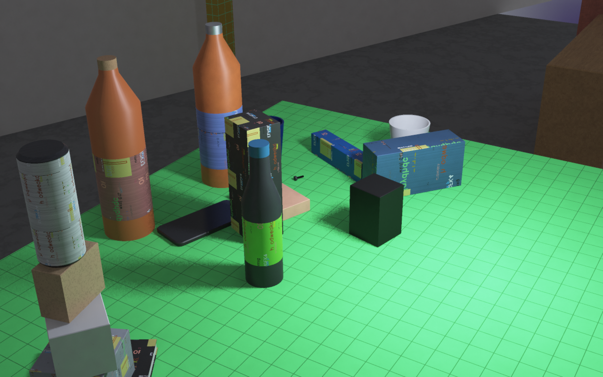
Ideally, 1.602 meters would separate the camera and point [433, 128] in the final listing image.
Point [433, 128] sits 3.698 meters from the camera.
